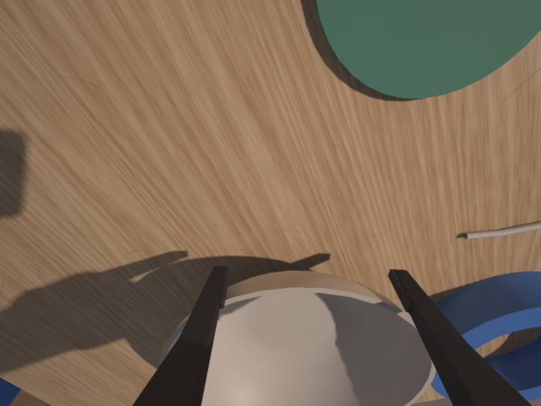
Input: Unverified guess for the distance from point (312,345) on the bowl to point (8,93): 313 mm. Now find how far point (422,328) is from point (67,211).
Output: 179 mm
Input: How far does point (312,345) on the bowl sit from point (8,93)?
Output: 224 mm
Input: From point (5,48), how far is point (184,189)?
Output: 87 mm
